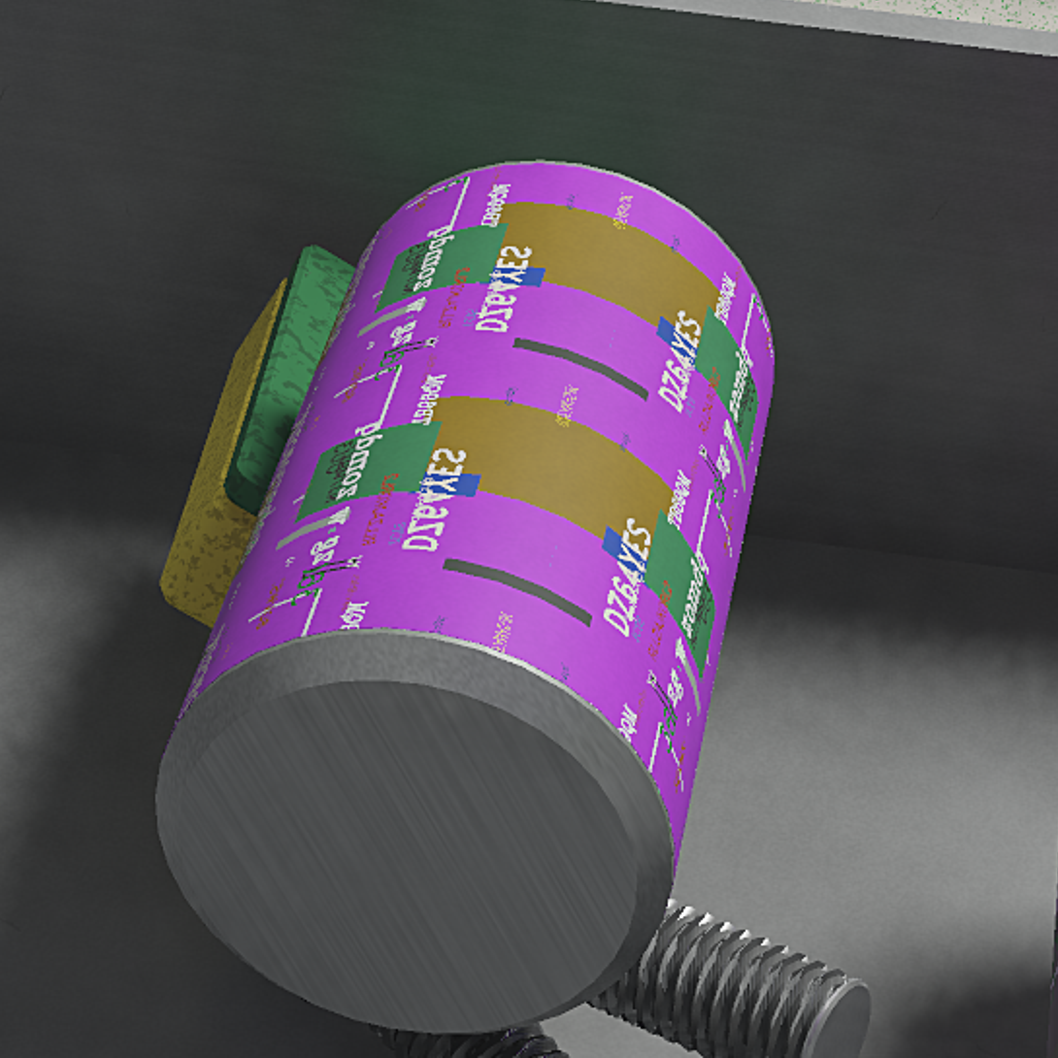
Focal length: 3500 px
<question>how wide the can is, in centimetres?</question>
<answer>6.4</answer>
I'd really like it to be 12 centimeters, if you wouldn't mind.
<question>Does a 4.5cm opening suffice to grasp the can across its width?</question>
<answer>No.</answer>
